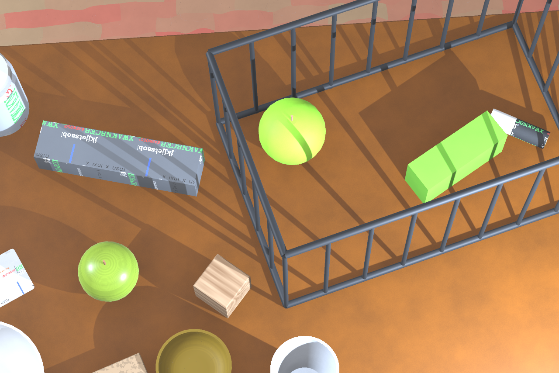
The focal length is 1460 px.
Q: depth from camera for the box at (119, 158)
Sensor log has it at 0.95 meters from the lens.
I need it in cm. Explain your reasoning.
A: Depth = 95.0 cm (given)
Answer: 95.0 cm
